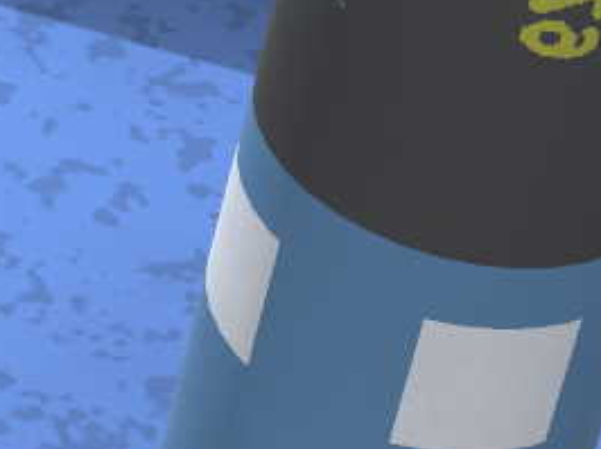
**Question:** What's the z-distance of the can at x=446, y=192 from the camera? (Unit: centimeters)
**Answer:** 69.5

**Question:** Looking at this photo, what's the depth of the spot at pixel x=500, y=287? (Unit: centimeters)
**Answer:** 70.4

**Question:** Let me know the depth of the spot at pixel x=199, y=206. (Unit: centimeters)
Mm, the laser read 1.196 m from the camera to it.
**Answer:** 119.6

